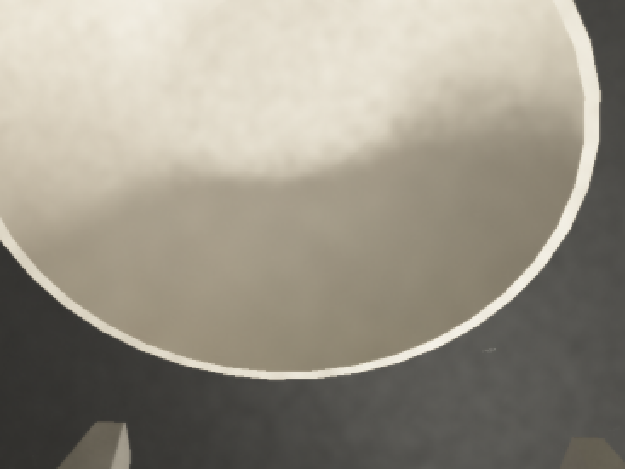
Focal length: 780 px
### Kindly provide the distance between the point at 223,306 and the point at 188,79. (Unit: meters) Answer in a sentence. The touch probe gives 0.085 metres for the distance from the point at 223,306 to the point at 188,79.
It's 0.085 metres.

